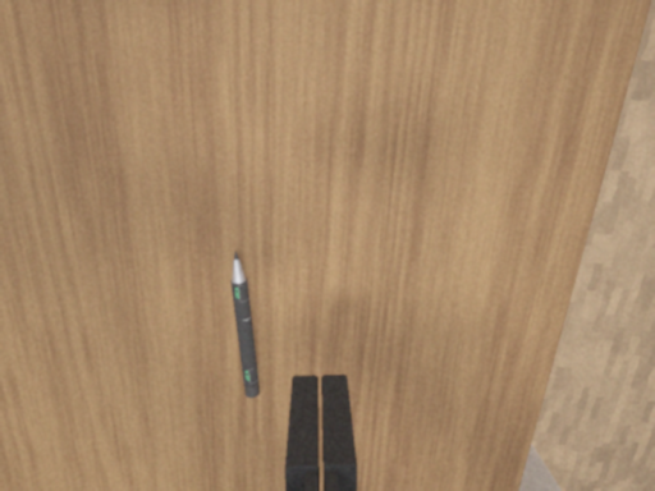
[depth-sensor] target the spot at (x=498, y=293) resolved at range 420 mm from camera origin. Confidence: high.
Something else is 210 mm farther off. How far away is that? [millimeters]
630 mm

